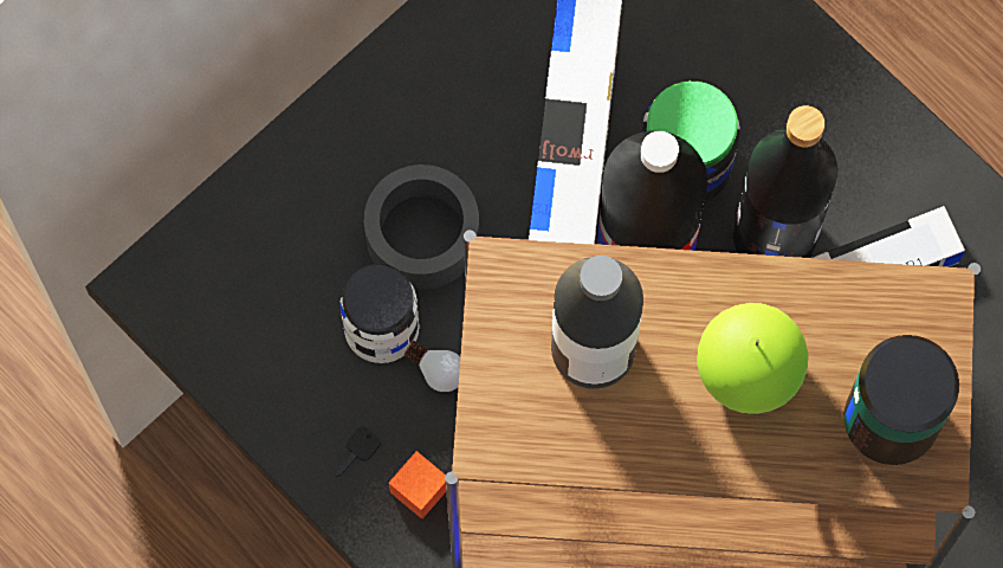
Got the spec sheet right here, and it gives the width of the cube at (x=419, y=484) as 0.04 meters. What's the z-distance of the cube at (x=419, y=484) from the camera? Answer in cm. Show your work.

Real size = 4.0 cm (given)
Endpoints: (401, 470), (437, 500)
Size in the image = sqrt((437 - 401)^2 + (500 - 470)^2) = 47 px
Focal length: about 3040 px
Depth = focal length * real size / size in the image = 3040 * 4.0 / 47 = 258.7 cm
